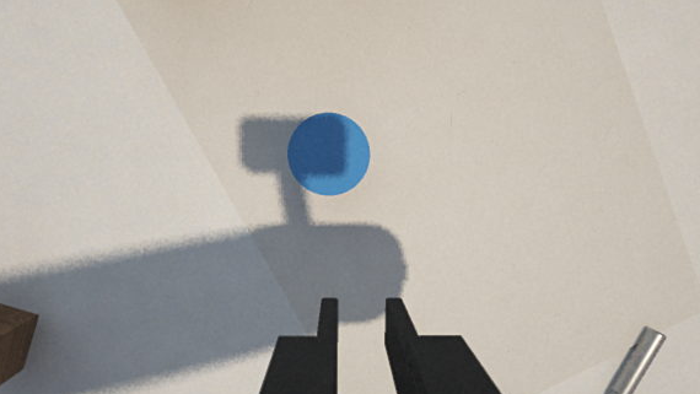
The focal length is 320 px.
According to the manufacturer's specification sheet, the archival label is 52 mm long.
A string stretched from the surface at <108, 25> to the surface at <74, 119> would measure 59 mm.
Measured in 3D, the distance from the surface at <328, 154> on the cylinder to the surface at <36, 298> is 210 mm.
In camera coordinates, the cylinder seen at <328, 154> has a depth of 176 mm.
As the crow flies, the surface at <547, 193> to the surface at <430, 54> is 121 mm.
